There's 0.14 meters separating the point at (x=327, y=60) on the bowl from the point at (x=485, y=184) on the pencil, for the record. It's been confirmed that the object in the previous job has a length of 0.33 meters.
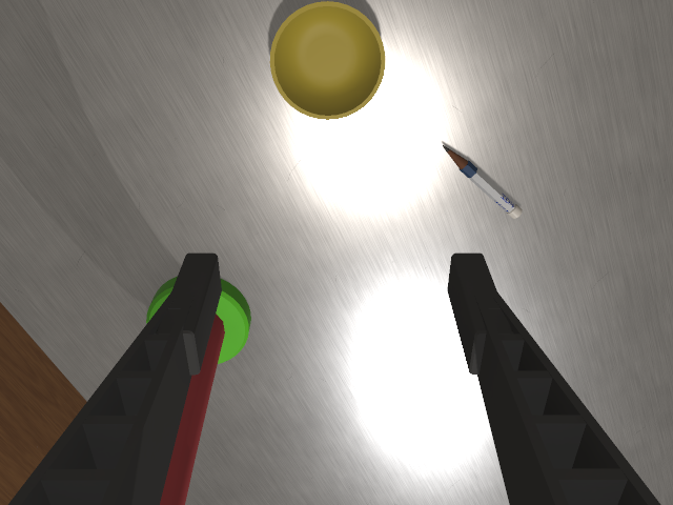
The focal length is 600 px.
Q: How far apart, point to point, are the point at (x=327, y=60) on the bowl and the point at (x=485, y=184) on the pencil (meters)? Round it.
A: 0.14 meters
